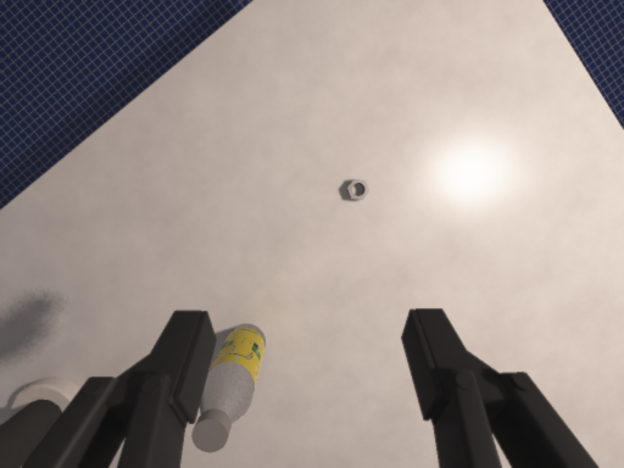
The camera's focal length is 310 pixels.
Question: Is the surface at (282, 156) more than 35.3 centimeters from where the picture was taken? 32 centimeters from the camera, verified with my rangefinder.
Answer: nope

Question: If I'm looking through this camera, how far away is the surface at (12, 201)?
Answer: approx. 31.6 centimeters

